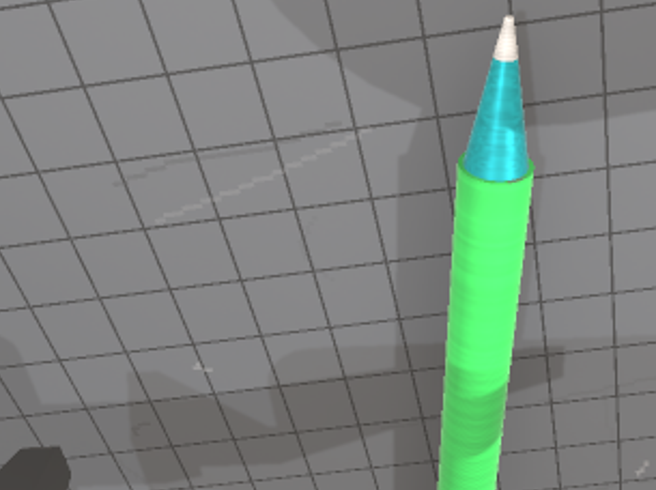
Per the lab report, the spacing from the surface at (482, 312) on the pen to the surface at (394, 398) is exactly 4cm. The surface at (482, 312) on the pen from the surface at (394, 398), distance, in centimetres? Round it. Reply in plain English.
I get 4cm.

